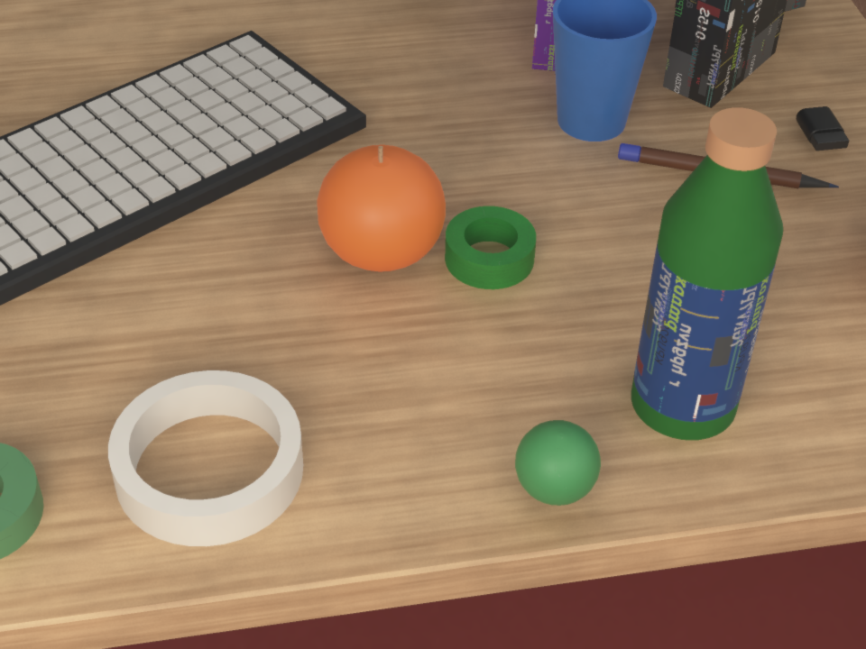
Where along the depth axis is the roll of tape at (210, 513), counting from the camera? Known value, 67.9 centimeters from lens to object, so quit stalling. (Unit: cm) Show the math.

Distance = 67.9 cm, as given
So the depth is 67.9 cm.
